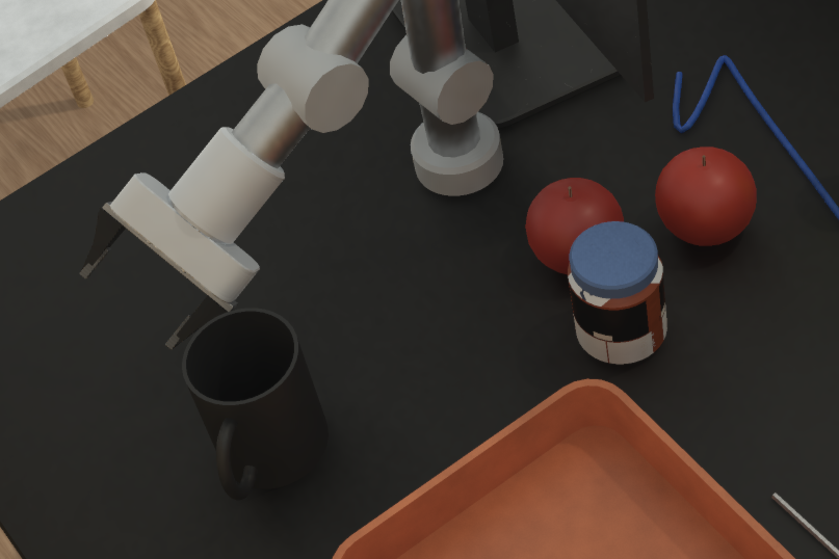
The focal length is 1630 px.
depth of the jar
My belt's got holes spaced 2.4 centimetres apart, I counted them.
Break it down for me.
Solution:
Real span ≈ 11.0 cm
Edge pixels: (611, 221), (622, 363)
Span in pixels = sqrt((622 - 611)^2 + (363 - 221)^2) = 142 px
Distance from the camera = focal length * real span / span in pixels = 1630 * 11.0 / 142 = 126.3 cm
